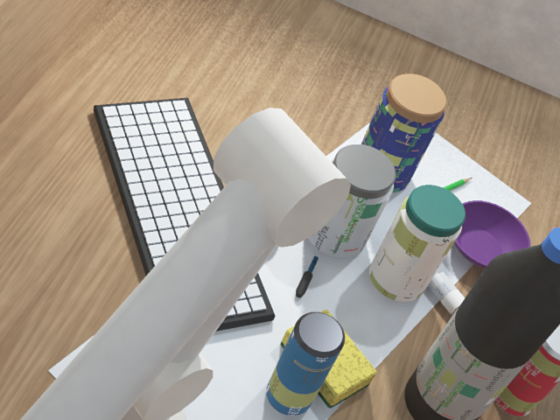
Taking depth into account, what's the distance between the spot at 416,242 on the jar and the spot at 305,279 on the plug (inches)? Approximately 5.8 inches.
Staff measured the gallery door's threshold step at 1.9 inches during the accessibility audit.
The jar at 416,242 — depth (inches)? Approximately 41.7 inches.
